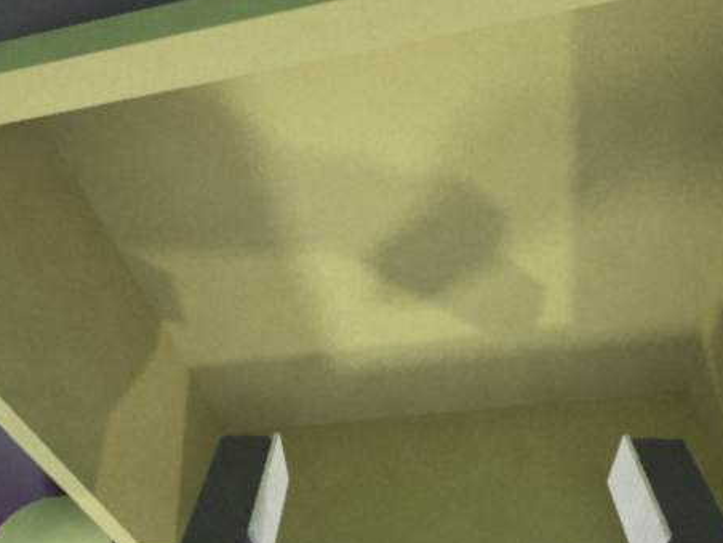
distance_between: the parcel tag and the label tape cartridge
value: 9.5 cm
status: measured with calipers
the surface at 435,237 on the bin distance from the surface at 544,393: 6.7 cm.
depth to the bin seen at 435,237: 13.6 cm.
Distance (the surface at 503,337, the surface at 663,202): 5.5 cm.
